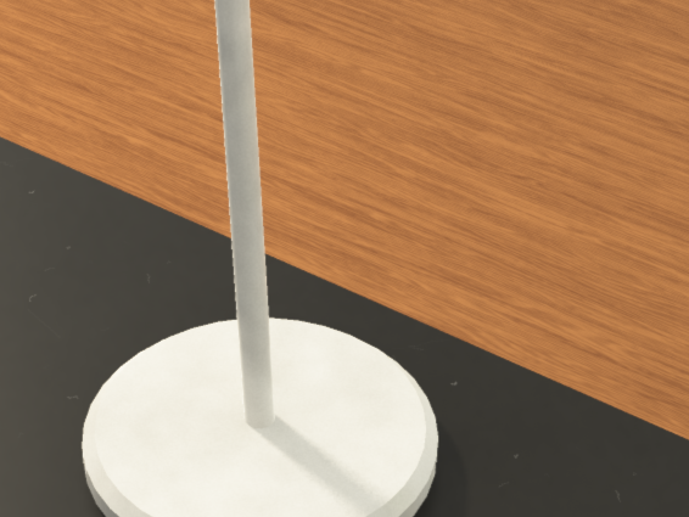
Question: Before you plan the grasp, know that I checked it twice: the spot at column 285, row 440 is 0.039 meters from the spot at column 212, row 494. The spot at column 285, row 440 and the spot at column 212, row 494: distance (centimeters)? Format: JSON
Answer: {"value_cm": 3.9}

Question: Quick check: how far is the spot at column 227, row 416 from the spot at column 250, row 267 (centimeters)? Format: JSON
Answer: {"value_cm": 6.9}

